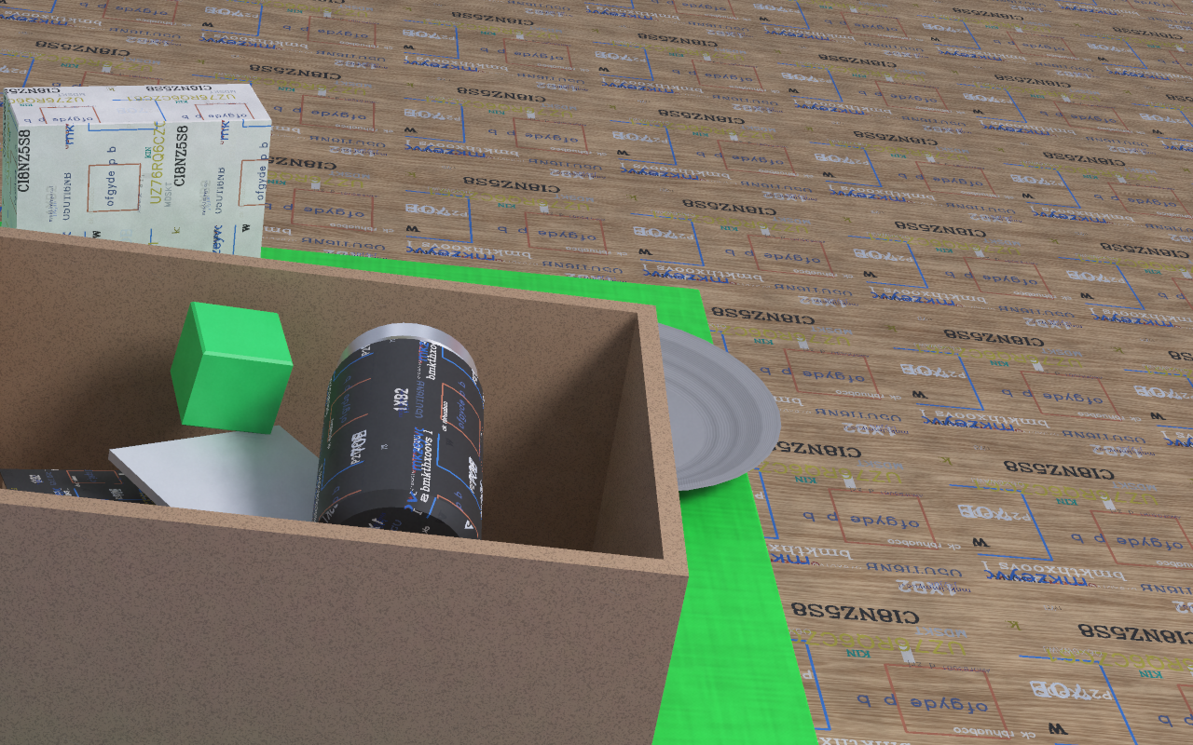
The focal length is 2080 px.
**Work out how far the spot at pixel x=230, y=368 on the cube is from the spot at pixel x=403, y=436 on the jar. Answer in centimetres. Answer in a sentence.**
The Euclidean distance from the spot at pixel x=230, y=368 on the cube to the spot at pixel x=403, y=436 on the jar measures 14.4 cm.

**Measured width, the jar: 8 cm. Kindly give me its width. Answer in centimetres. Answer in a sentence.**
The span of the jar from edge to edge is 8 cm.

